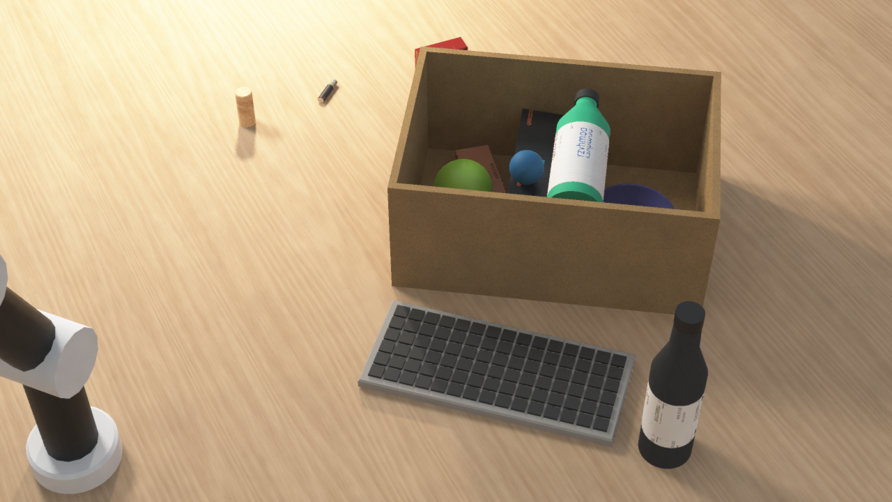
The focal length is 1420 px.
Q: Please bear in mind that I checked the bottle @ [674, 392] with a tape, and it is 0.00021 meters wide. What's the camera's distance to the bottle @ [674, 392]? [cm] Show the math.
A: 0.00021 meters can't be right, so I'll go by the picture.
Real size ≈ 5.8 cm
Endpoints: (649, 380), (704, 389)
Size in pixels = √((704 − 649)² + (389 − 380)²) = 56 px
Depth = focal length × real size / size in pixels = 1420 × 5.8 / 56 = 147.1 cm
